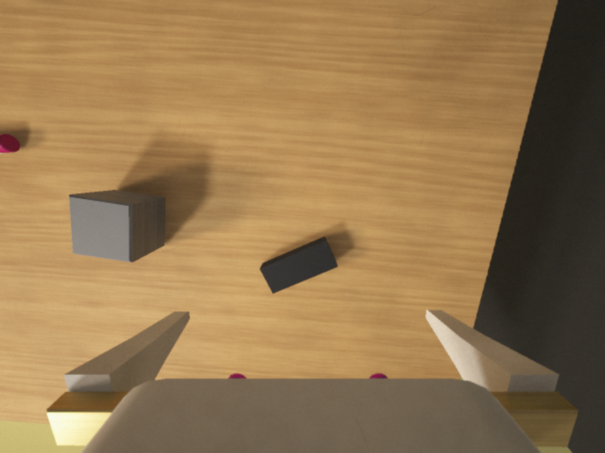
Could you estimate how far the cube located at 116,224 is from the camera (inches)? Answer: 7.2 in
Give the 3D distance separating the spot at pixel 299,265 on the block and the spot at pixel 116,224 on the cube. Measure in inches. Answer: 5.7 in
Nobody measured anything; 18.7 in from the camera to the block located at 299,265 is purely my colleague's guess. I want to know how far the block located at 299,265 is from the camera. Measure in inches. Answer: 8.7 in
